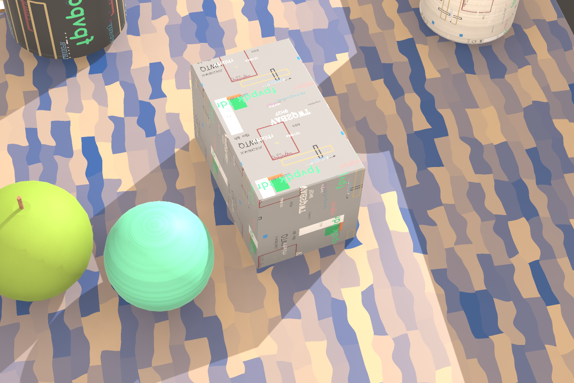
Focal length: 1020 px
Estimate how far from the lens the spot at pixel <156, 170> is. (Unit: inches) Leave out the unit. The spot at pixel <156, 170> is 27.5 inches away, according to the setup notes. 27.5
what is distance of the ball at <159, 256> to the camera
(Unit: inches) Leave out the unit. 22.9
